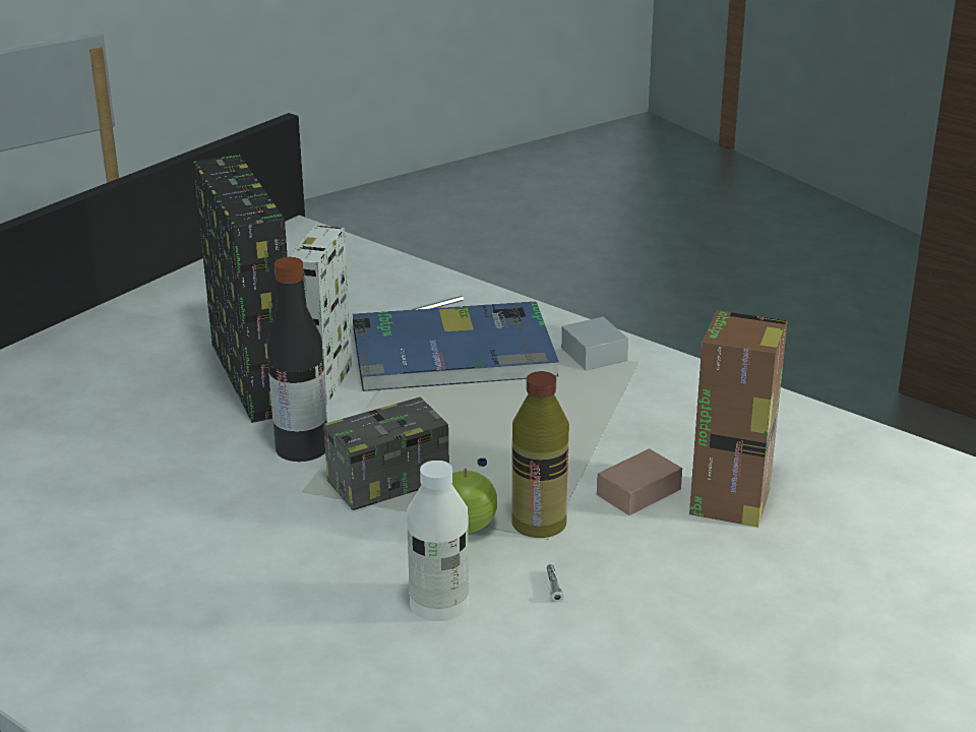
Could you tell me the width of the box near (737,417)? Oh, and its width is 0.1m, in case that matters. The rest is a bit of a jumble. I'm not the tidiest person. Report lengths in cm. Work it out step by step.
Actual size = 10.0 cm (as stated)
There's nothing to calculate: the width is 10.0 cm.
